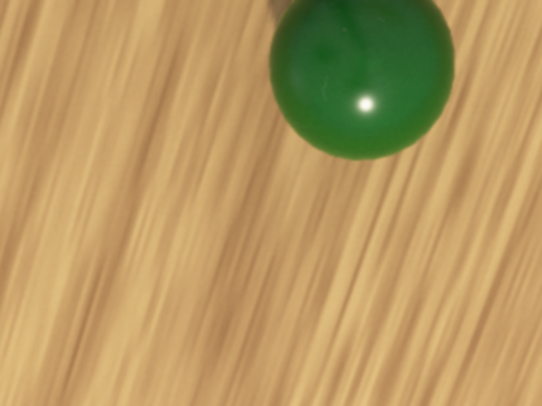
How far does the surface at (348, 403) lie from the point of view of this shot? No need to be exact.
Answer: 0.25 meters
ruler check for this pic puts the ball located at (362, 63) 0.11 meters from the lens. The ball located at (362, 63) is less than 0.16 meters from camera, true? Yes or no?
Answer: yes
